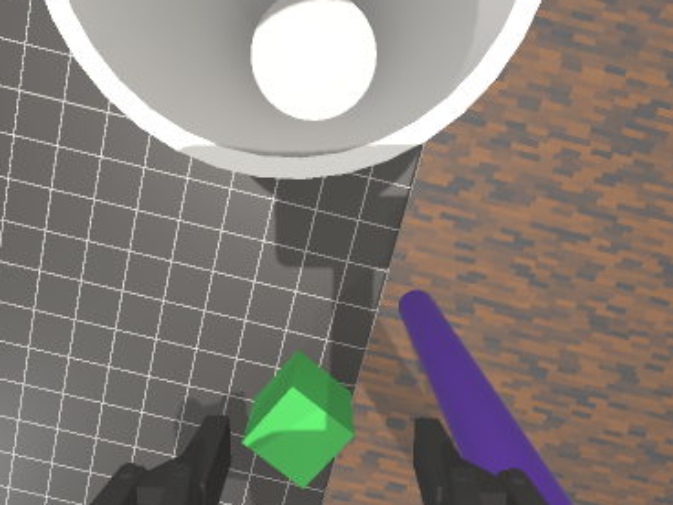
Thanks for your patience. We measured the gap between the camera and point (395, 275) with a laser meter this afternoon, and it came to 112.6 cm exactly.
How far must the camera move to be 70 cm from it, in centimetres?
That comes to 42.6 cm.

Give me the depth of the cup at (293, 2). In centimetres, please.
14.4 cm from the camera.

